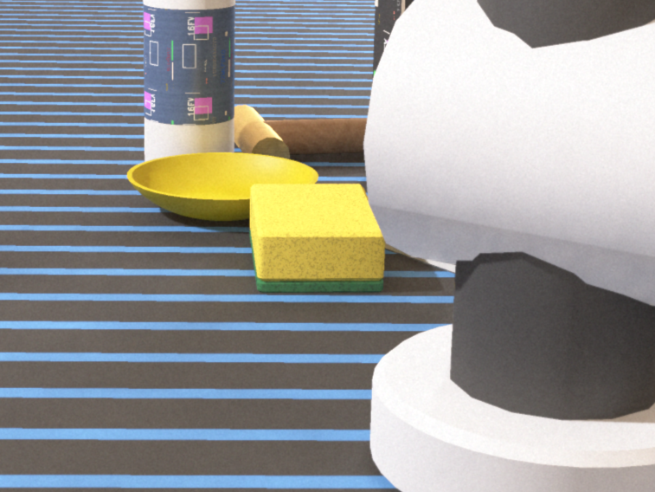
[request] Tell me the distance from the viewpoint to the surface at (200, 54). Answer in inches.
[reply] approx. 35.5in
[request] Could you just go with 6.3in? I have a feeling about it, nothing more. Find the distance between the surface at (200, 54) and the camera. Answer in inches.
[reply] approx. 35.5in
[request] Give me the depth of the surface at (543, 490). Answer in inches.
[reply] approx. 18.7in
